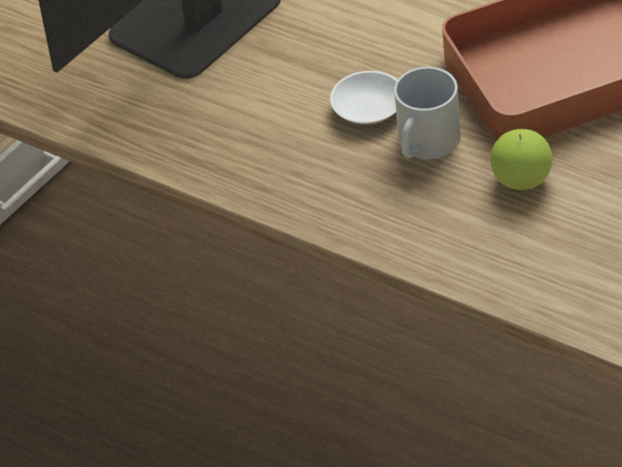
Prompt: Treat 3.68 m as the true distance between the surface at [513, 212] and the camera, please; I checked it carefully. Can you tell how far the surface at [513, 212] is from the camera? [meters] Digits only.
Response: 3.68

